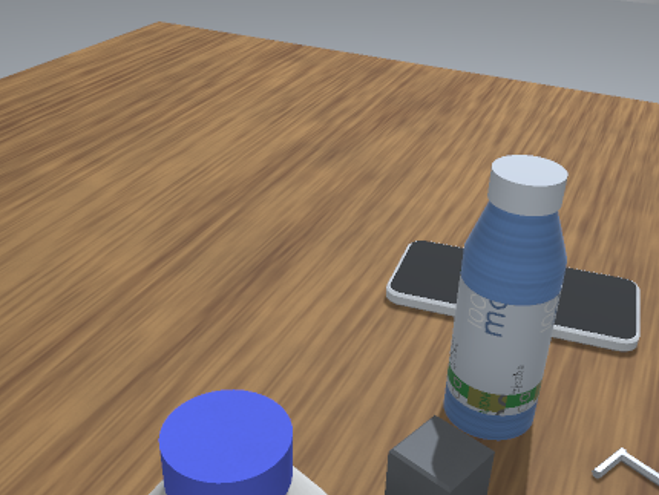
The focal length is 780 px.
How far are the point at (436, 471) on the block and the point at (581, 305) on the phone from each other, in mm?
181 mm
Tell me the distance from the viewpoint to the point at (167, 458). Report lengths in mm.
169 mm
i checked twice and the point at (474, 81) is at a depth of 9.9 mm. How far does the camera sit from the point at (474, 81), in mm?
Roughly 806 mm. The 9.9 mm figure must have the wrong number or unit.
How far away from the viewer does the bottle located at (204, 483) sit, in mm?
164 mm
